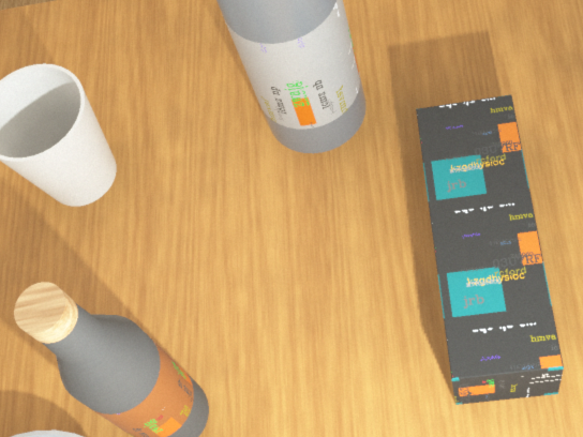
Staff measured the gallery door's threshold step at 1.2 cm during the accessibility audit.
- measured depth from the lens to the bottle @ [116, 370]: 56.2 cm
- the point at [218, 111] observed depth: 82.8 cm
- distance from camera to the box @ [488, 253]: 64.5 cm
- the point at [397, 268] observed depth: 72.6 cm
